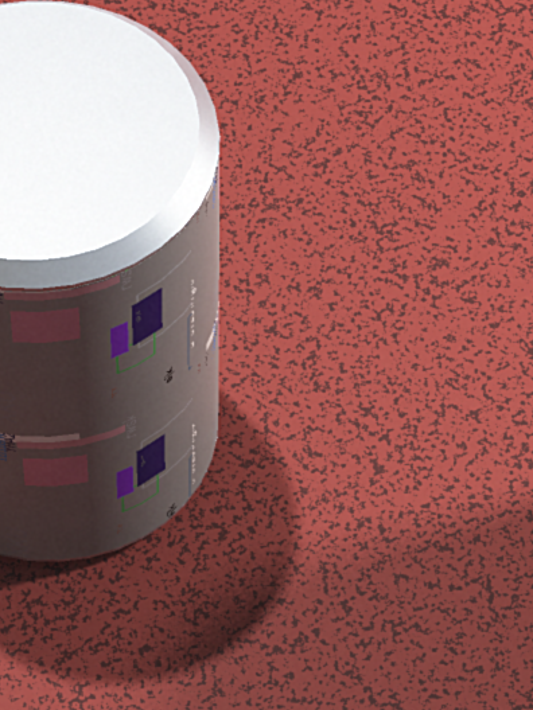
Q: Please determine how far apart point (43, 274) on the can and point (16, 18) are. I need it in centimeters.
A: Straight line: 6.4 cm.
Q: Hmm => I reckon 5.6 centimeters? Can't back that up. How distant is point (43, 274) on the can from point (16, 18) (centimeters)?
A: 6.4 cm or so.
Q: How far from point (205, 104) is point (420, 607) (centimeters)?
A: Just about 12.9 cm.
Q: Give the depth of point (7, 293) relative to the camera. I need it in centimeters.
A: It's 63.4 cm away.
